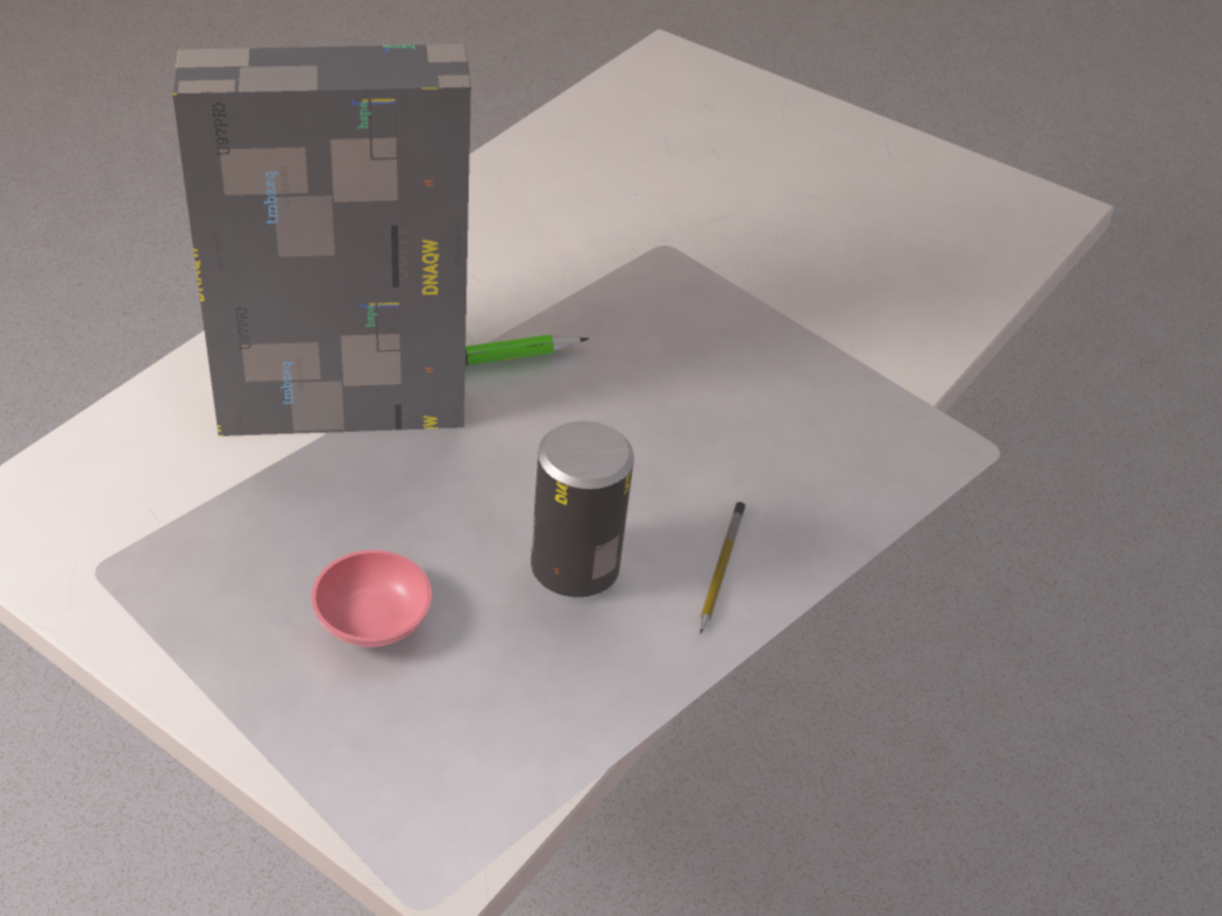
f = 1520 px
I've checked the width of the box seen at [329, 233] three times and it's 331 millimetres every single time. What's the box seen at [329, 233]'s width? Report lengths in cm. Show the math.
Real size = 33.1 cm (as stated)
No estimate is needed, so the answer is 33.1 cm.
